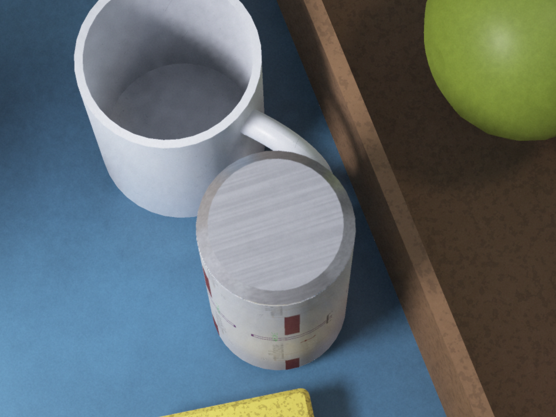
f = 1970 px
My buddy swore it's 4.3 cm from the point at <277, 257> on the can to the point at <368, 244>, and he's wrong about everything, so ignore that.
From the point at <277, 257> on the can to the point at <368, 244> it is 14.3 cm.
